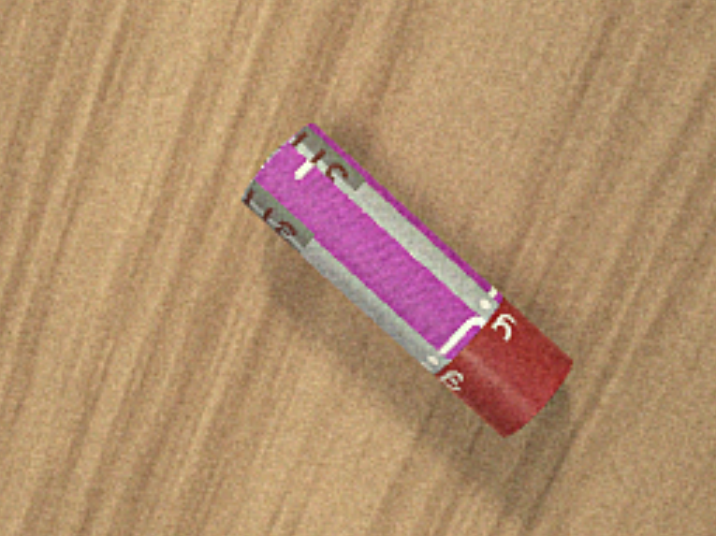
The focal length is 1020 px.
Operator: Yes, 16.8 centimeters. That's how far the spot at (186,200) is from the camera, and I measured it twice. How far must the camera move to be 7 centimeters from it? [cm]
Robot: 9.8 centimeters
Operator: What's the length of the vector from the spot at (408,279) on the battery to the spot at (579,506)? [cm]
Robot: about 5.1 centimeters
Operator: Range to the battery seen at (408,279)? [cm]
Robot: about 14.6 centimeters
